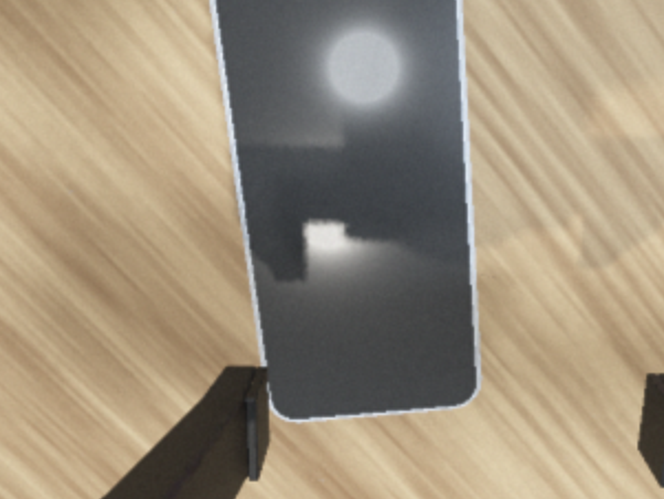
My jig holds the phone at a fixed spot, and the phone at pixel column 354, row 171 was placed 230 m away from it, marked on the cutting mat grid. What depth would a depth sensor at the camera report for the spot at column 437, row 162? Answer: Around 228 millimeters.
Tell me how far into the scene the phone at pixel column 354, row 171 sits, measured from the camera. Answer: Roughly 230 millimeters. The 230 m figure must have the wrong number or unit.
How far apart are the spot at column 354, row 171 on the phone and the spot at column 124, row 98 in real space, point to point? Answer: Somewhere around 78 millimeters.
